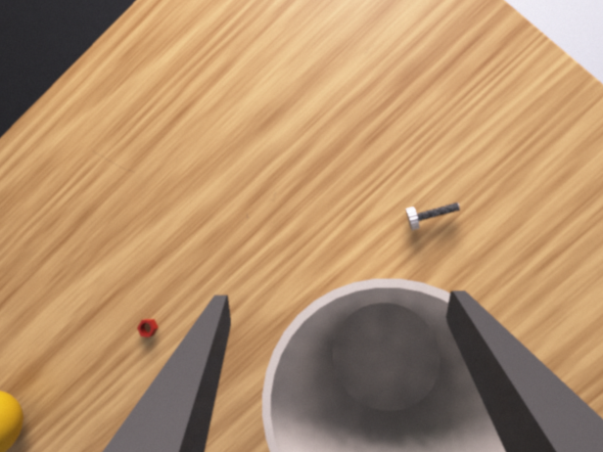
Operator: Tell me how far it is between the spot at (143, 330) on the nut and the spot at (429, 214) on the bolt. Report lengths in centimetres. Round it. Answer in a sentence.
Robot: The direct distance between the spot at (143, 330) on the nut and the spot at (429, 214) on the bolt works out to 18 cm.
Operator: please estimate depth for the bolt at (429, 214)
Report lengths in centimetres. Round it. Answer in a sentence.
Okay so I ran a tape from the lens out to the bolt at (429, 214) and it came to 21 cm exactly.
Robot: The range from the camera to the bolt at (429, 214) is 21 cm.
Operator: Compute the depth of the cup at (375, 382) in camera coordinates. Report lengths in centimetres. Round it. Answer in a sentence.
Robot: The z-distance from the camera to the cup at (375, 382) is 21 cm.
